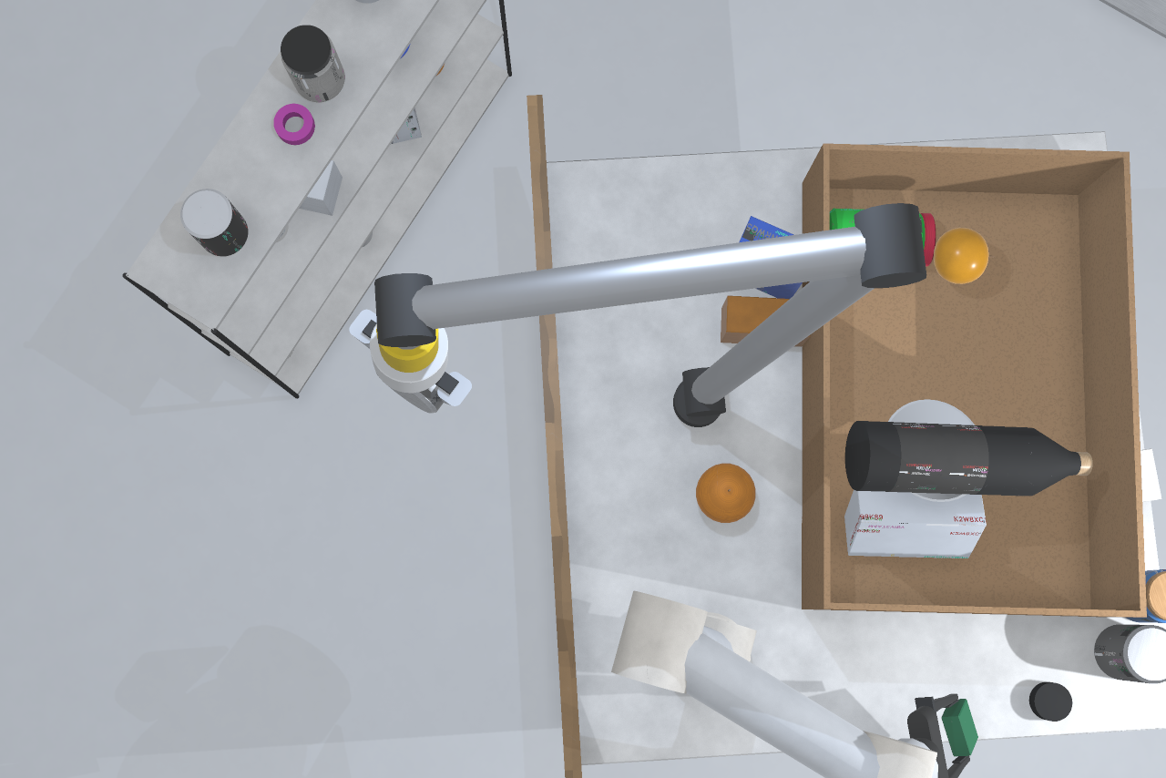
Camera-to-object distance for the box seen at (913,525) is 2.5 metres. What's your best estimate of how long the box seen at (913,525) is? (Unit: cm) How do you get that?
Depth ≈ 250.0 cm (given)
Edge pixels: (845, 522), (983, 527)
Apparent size = √((983 − 845)² + (527 − 522)²) = 138 px
Focal length ≈ 1400 px
Physical size = depth × apparent size ÷ focal length = 250.0 × 138 ÷ 1400 = 24.6 cm
